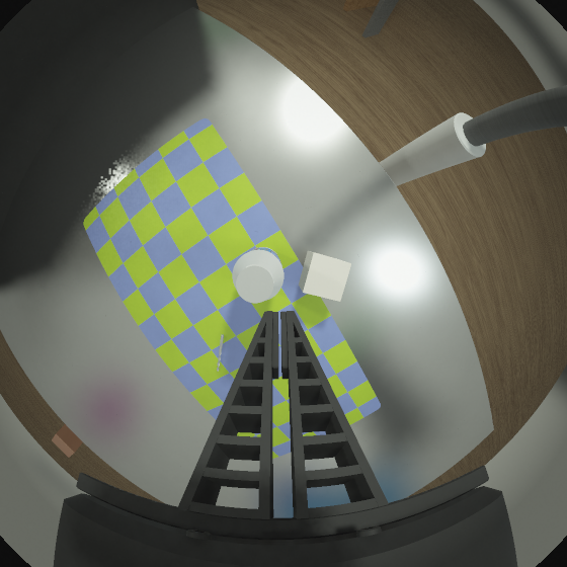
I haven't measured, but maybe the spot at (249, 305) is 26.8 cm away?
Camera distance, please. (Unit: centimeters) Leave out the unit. 32.9
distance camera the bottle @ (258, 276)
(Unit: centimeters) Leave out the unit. 18.4
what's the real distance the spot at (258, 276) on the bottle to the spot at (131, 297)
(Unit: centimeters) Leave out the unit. 26
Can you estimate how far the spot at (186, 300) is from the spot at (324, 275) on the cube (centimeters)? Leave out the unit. 19.8
